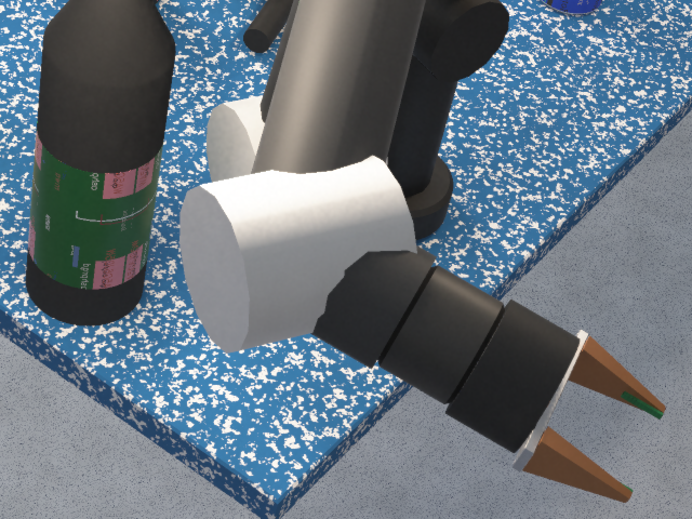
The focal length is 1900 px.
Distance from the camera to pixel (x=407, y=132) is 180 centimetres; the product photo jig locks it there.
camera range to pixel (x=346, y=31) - 136 centimetres
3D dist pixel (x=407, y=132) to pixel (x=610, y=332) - 147 centimetres
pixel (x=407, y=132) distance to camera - 180 centimetres
